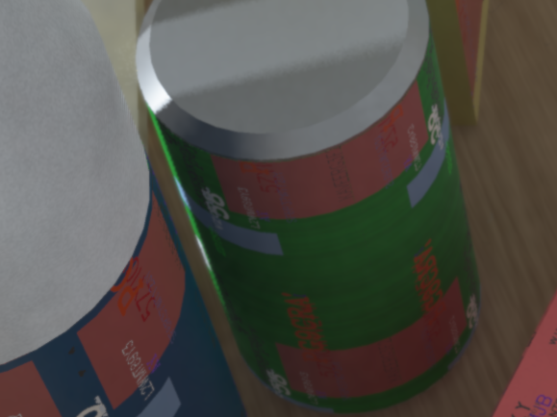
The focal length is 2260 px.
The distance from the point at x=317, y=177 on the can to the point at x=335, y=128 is 13 mm.
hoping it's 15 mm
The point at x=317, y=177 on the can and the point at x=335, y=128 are 13 mm apart.
